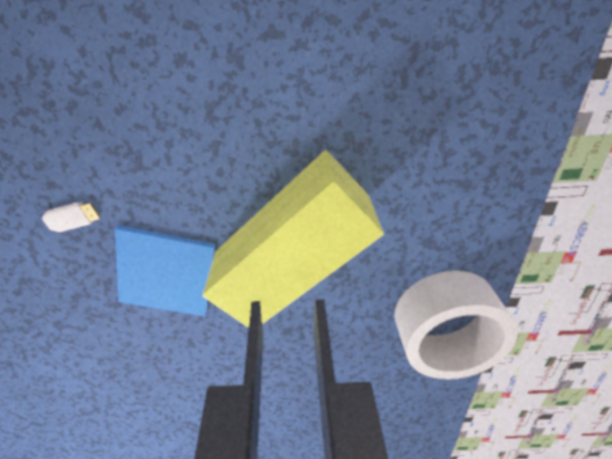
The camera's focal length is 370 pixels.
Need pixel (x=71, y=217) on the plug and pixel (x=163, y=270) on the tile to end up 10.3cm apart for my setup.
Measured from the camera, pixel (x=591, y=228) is 106.6cm away.
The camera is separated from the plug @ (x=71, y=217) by 29.8cm.
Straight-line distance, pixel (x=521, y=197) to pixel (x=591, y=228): 97.6cm.
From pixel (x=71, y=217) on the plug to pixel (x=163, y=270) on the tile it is 8.5cm.
